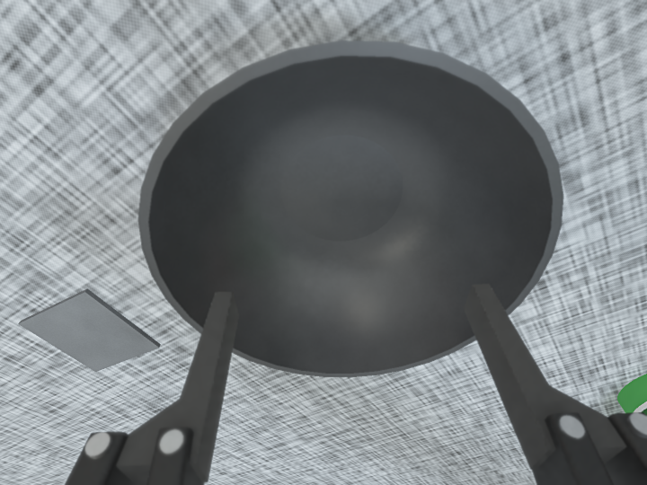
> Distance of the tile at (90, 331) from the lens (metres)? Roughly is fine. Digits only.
0.22
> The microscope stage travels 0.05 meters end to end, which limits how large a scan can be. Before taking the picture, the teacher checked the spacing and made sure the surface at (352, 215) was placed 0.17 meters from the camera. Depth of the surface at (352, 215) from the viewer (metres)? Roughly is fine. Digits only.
0.17
